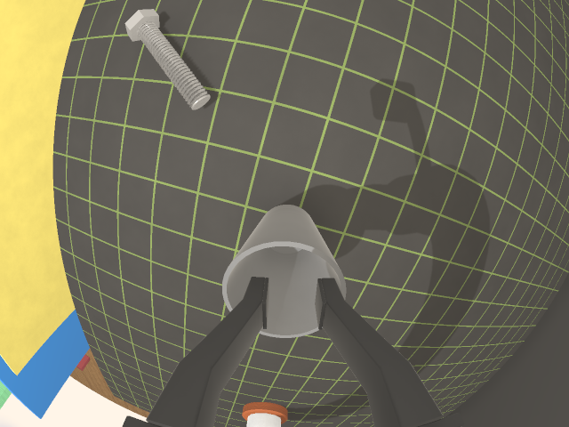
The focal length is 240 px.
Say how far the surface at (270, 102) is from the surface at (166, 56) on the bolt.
~104 mm

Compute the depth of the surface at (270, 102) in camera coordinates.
~197 mm

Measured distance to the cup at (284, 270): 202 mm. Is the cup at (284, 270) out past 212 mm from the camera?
no

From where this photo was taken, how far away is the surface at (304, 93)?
~180 mm

